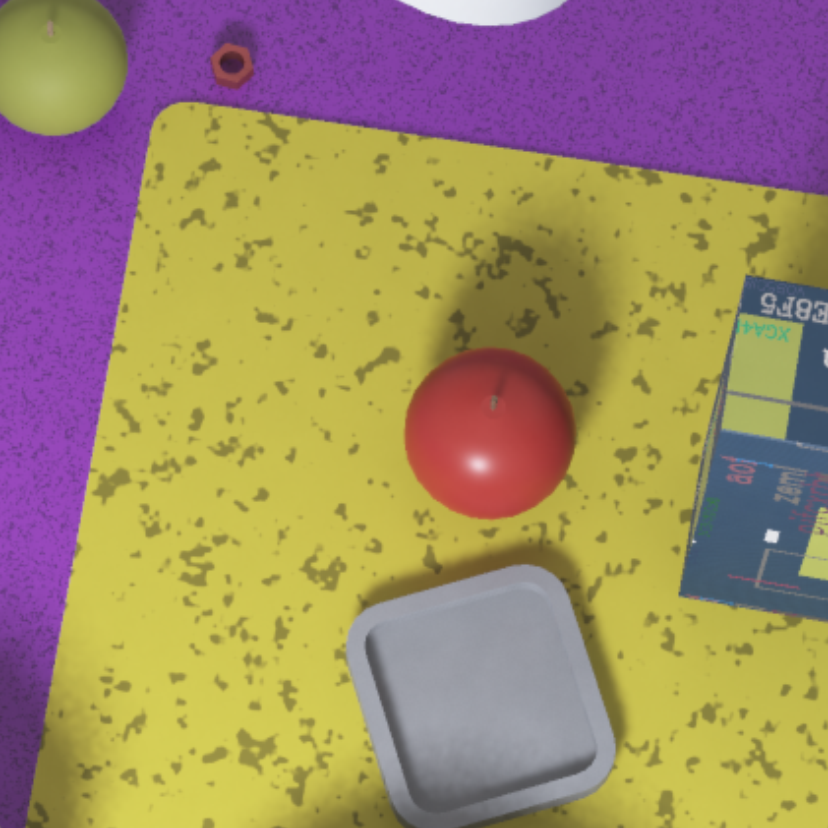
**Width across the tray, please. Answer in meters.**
0.09

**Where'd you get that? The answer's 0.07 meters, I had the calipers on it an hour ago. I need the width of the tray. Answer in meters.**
0.07

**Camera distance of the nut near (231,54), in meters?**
1.64

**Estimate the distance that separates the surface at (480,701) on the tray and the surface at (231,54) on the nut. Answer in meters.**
0.23

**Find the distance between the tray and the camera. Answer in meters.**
1.57

